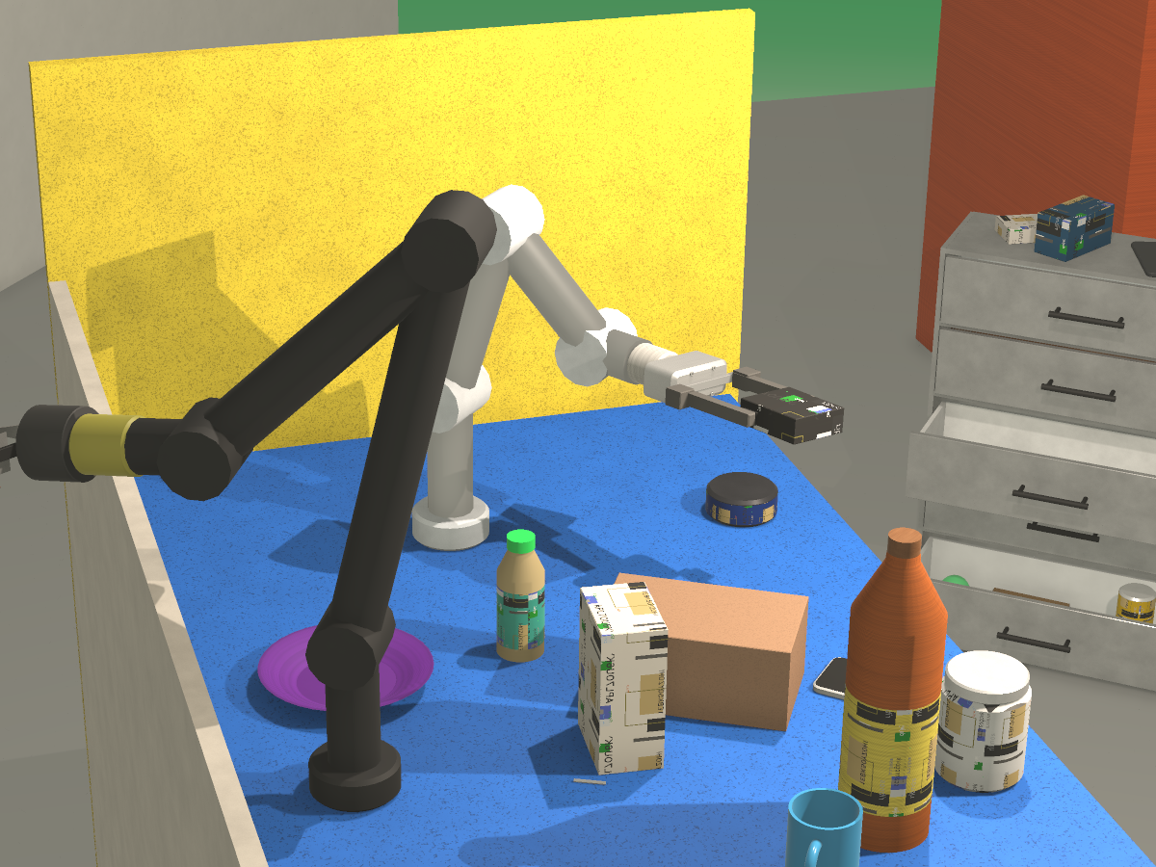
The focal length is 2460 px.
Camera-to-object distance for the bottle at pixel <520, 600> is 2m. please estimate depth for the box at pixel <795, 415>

1.97m from the camera.

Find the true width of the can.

0.06m

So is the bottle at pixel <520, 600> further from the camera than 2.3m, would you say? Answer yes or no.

no

